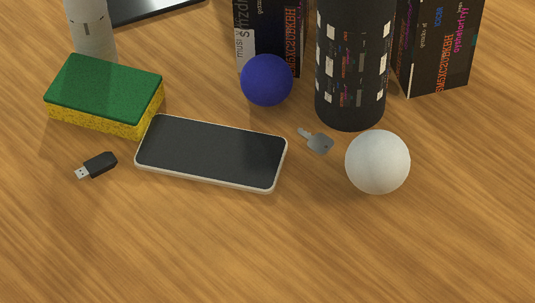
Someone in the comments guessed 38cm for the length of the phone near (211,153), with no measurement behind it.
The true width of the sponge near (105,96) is 8cm.
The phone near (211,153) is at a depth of 102cm.
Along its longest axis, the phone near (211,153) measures 15cm.
